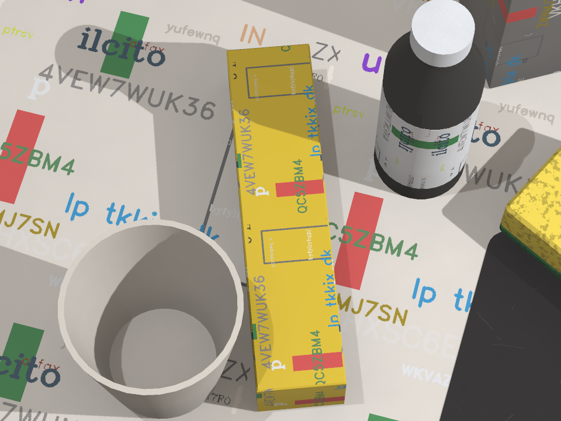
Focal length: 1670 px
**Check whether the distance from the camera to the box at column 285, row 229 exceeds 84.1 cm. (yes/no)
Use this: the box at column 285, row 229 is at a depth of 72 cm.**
No

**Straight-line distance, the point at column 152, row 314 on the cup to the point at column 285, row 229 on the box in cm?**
7.1 cm

